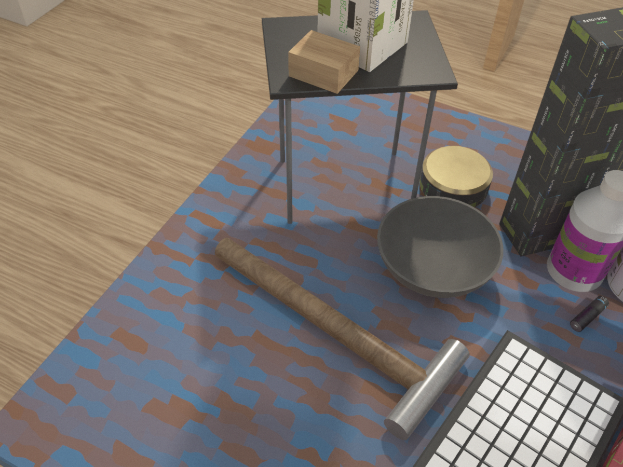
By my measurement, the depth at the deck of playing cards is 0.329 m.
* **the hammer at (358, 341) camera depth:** 0.66 m
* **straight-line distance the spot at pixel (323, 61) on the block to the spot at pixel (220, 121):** 1.251 m
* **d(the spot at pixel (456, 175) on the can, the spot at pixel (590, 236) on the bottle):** 0.182 m
